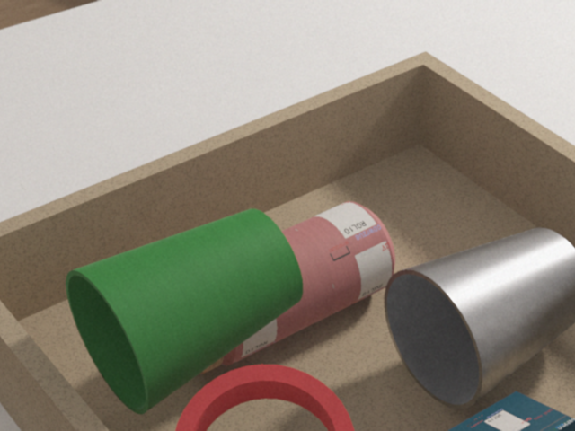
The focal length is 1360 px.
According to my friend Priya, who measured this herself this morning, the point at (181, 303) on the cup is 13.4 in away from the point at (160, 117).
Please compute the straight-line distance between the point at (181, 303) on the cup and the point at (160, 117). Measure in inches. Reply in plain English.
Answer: Measured in 3D, the distance from the point at (181, 303) on the cup to the point at (160, 117) is 13.4 in.
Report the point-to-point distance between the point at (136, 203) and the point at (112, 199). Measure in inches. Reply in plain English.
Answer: The segment joining the point at (136, 203) and the point at (112, 199) has a length of 0.7 in.
